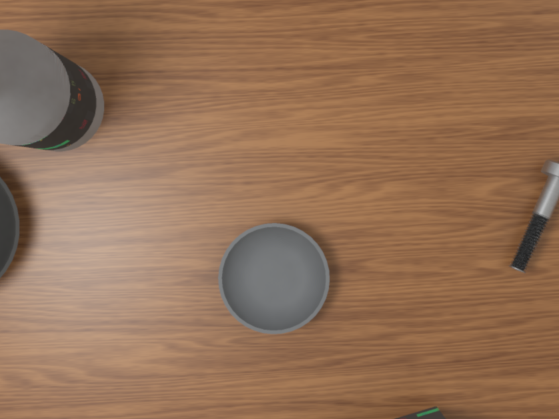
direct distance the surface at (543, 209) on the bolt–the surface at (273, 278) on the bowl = 23 centimeters
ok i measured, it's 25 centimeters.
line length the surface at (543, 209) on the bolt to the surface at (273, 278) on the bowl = 25 centimeters
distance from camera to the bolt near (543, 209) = 96 centimeters
